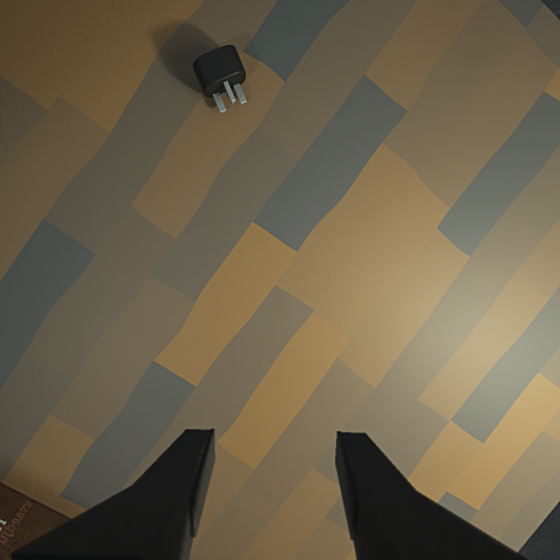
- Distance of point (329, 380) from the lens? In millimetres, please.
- Point (329, 380) sits about 435mm away.
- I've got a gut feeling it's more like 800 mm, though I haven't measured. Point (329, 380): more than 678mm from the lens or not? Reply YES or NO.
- NO
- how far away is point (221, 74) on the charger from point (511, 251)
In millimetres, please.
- The distance is about 371mm.
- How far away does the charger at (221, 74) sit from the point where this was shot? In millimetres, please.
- I'd say 337mm.
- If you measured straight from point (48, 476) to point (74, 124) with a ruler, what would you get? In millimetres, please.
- About 375mm, straight-line.
